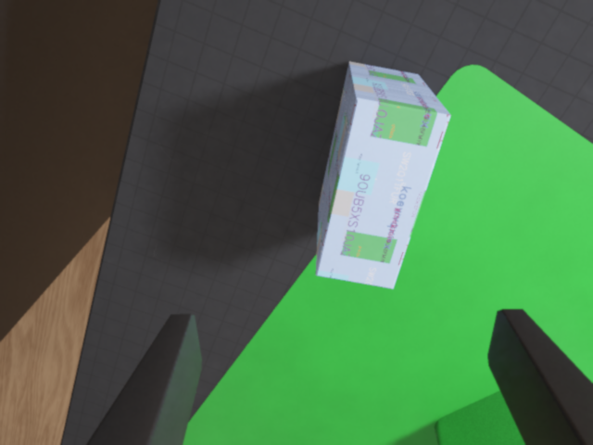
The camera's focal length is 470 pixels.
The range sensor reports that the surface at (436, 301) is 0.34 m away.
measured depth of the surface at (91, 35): 0.597 m.
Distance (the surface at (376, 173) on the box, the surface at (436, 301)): 0.168 m.
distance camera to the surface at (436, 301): 0.34 m.
